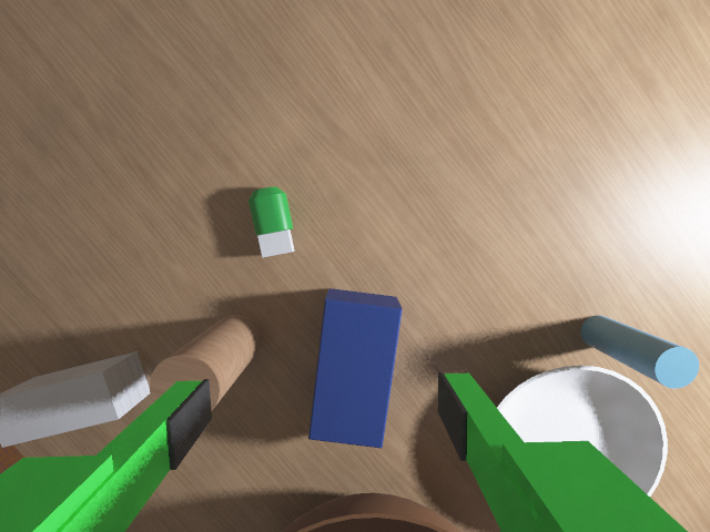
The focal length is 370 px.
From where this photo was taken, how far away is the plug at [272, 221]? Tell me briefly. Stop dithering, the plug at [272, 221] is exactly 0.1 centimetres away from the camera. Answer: Roughly 25.9 centimetres. The 0.1 centimetres figure must have the wrong number or unit.
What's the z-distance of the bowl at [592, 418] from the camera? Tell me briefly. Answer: The depth is 29.1 centimetres.
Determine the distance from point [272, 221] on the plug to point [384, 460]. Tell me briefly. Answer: About 21.3 centimetres.
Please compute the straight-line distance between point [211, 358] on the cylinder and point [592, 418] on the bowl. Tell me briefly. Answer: It's about 29.1 centimetres.
